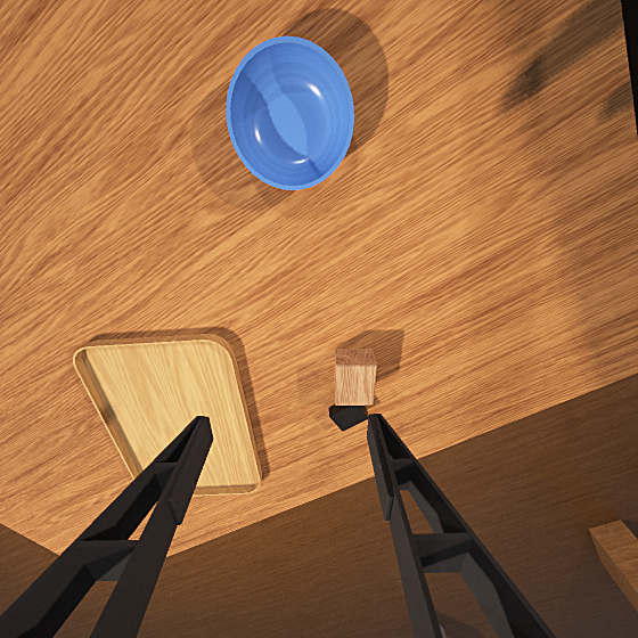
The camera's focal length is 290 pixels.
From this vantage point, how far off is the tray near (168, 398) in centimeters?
33.8 cm.
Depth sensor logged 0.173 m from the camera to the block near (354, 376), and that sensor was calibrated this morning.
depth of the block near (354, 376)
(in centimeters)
17.3 cm.
